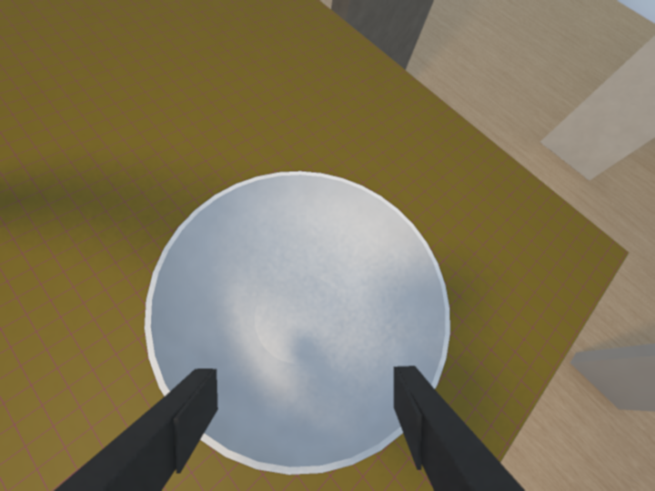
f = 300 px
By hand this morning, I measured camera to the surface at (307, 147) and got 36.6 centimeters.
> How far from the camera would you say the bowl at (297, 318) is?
27.4 centimeters
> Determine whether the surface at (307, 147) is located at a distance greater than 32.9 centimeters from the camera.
Yes
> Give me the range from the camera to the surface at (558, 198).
39.5 centimeters
